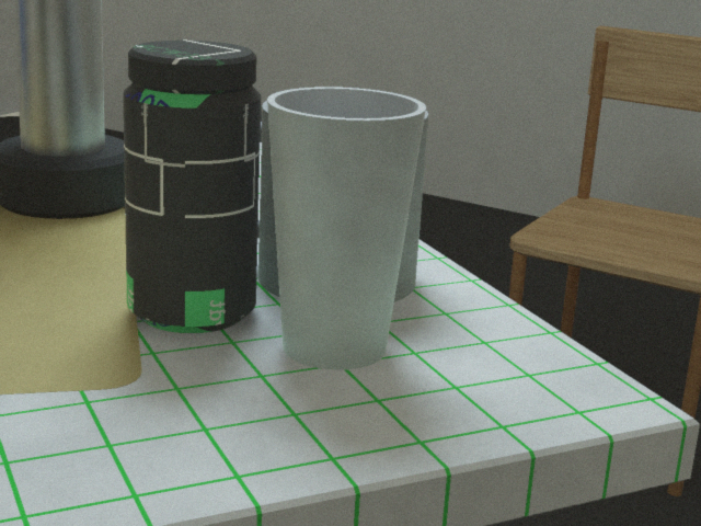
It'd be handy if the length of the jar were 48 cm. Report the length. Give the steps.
Distance ~ 51.2 cm
Edge pixels: (192, 41), (192, 332)
Size in the image = 332 - 41 = 291 px
Focal length ~ 1110 px
True size = distance * size in the image / focal length = 51.2 * 291 / 1110 = 13.4 cm
